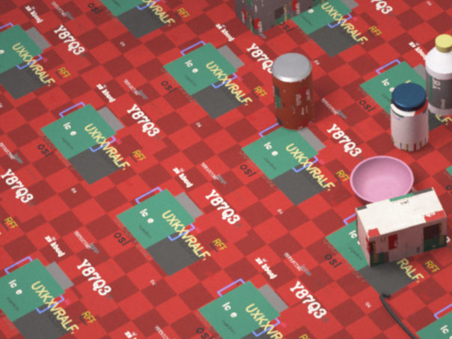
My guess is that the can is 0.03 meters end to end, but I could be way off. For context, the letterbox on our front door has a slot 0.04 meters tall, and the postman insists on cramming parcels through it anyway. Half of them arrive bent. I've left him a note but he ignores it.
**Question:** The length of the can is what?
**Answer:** Approx. 0.13 meters

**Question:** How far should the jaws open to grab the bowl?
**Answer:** Approx. 0.1 meters

